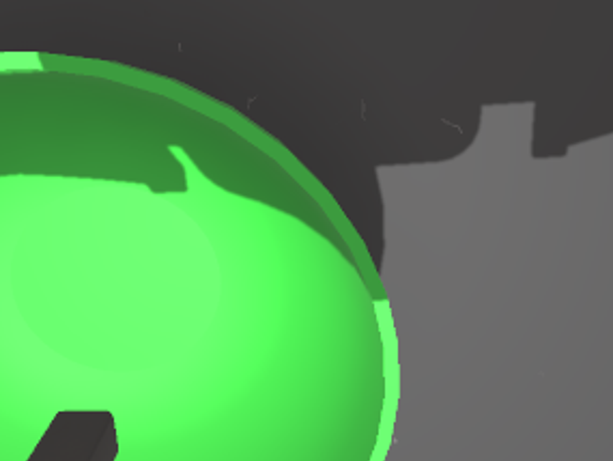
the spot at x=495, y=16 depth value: 7 inches
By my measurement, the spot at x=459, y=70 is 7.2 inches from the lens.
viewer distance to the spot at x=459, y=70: 7.2 inches
